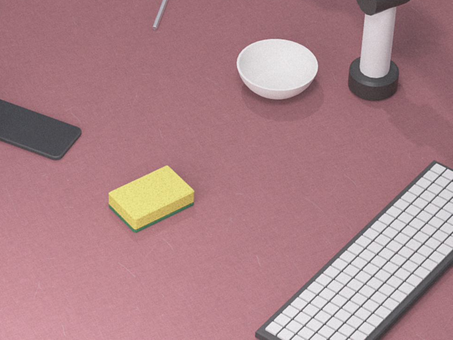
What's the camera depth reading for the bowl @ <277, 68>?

About 3.18 metres from the camera.

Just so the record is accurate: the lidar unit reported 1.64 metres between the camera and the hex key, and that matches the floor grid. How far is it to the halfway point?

It works out to 0.82 metres.

